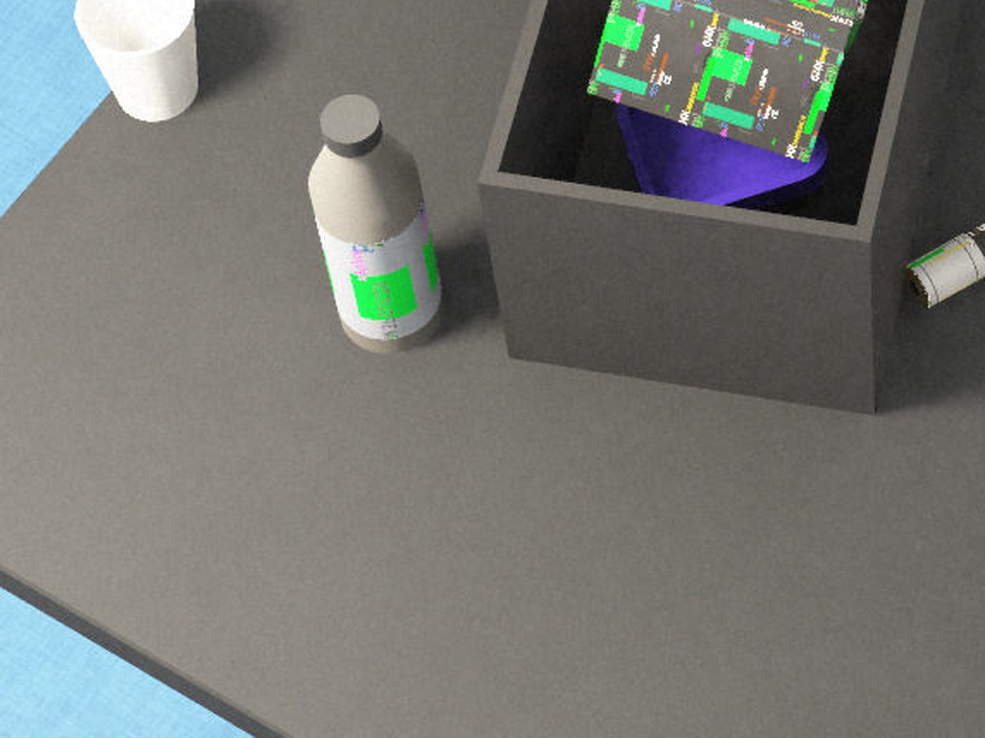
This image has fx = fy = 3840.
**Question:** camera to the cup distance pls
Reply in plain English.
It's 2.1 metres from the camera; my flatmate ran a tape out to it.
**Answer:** The answer is 2.1 metres.

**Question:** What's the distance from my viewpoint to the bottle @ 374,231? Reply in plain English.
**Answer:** The camera is 1.91 metres from the bottle @ 374,231.

